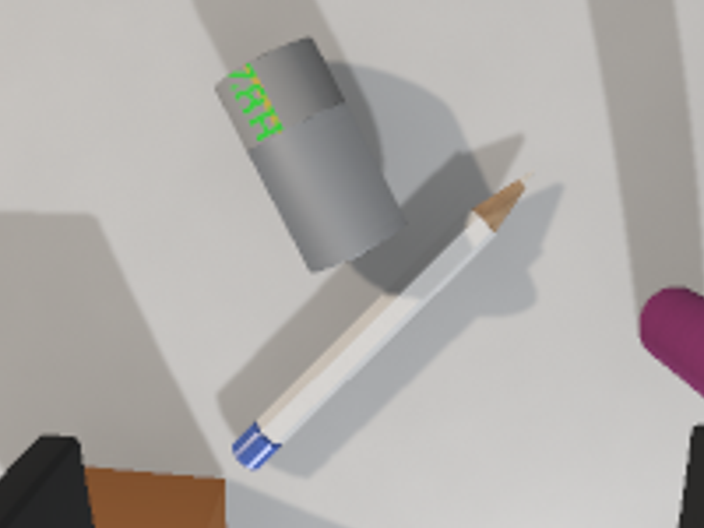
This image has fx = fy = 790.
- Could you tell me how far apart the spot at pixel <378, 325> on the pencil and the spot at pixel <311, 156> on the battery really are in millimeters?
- ~48 mm
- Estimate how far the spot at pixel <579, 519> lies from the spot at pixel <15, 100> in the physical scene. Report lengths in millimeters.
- ~197 mm
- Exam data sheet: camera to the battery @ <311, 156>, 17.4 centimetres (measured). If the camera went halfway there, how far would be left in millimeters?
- 87 mm
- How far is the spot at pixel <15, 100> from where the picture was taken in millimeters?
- ~198 mm
